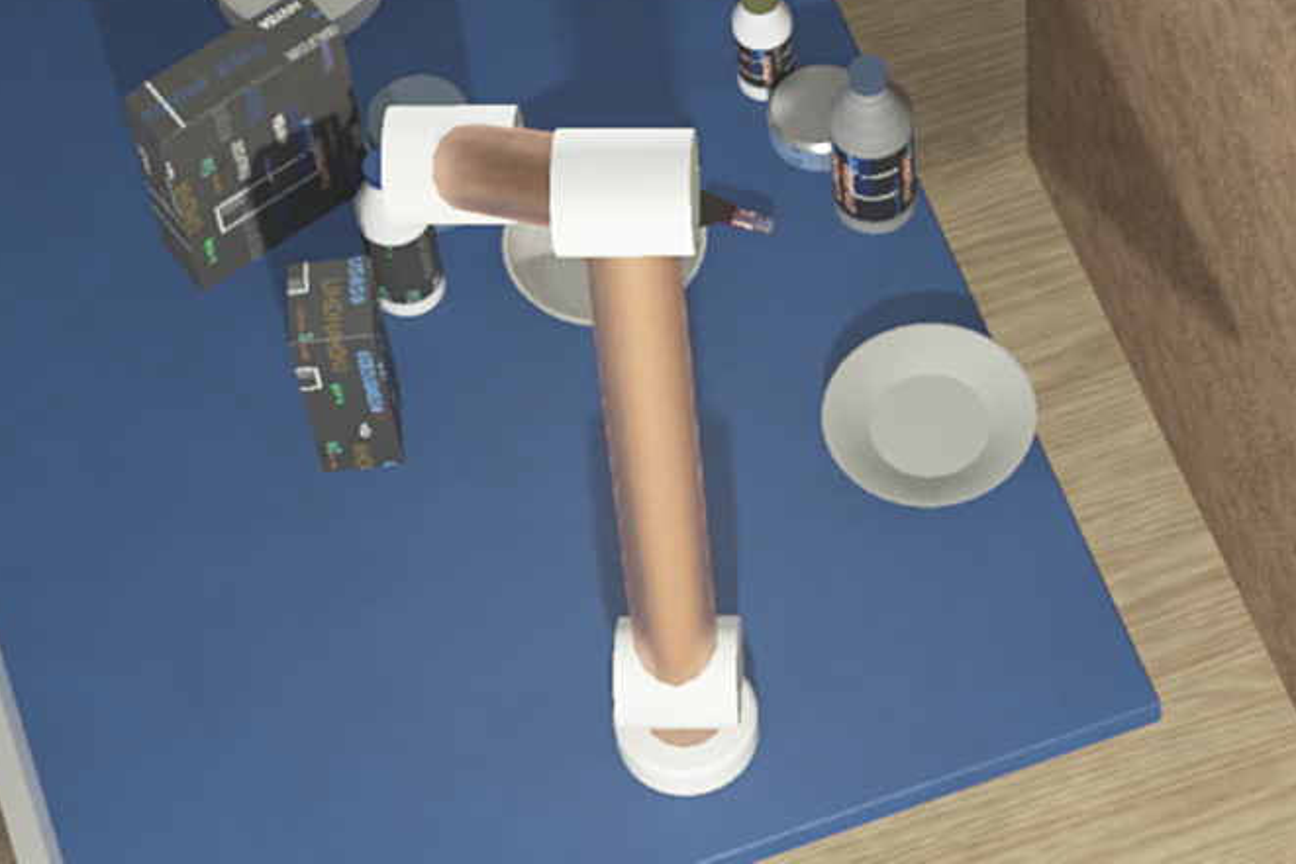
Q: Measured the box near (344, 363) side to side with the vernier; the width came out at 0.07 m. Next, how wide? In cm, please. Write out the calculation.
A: Actual size = 7.0 cm (your figure)
So the width is 7.0 cm.
